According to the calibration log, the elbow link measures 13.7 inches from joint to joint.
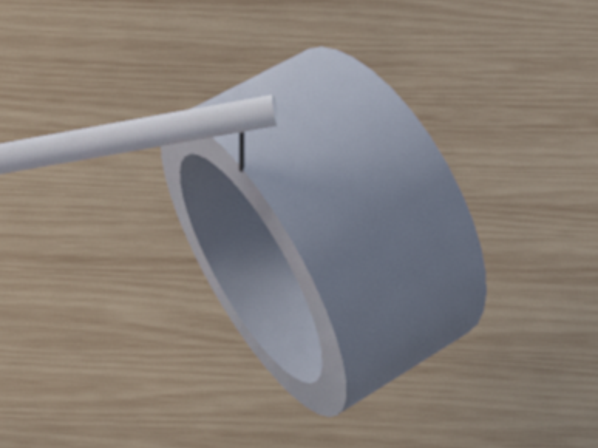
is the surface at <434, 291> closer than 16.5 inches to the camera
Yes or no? Yes
